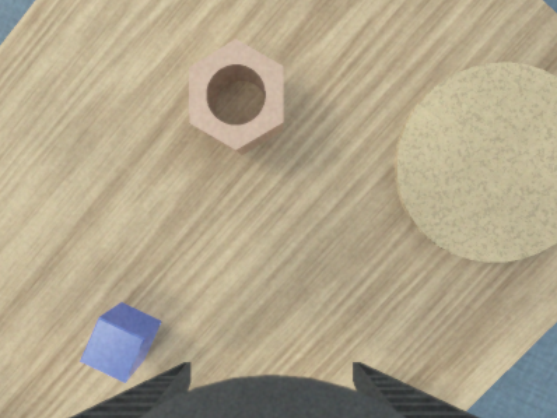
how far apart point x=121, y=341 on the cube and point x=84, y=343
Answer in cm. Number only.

3.8

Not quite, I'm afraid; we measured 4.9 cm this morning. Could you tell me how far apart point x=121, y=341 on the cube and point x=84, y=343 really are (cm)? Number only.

4.9

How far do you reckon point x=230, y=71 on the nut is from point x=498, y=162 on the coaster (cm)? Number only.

16.1

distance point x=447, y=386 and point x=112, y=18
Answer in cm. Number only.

30.2

